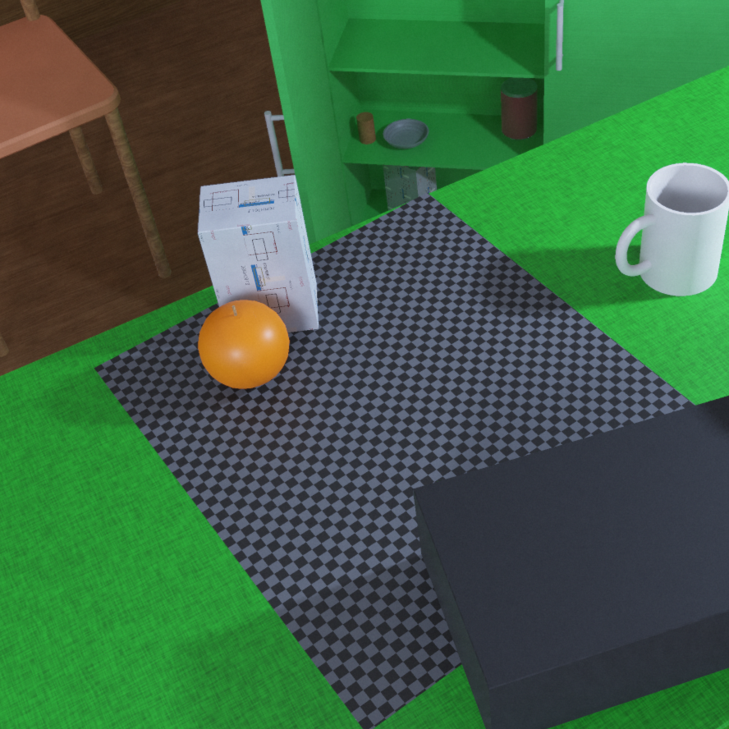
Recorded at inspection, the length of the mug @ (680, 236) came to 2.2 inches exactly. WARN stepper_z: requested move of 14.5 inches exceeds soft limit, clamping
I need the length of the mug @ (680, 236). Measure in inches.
2.2 inches.
